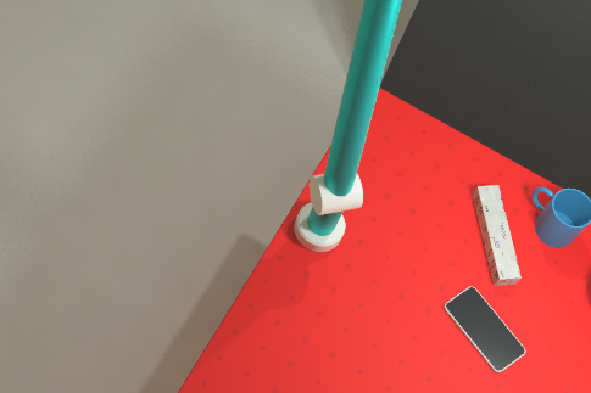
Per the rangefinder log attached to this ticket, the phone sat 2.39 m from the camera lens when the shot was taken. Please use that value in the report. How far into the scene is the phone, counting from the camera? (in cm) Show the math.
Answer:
Depth = 239.0 cm (your figure)
There's nothing to calculate: the depth is 239.0 cm.
